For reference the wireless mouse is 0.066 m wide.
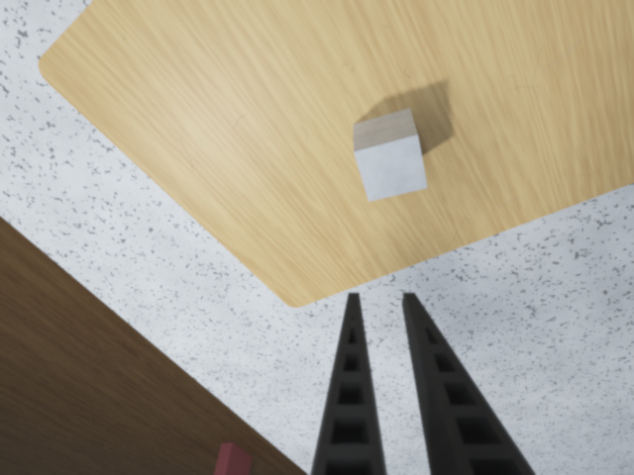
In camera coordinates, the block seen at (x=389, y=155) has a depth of 0.24 m.
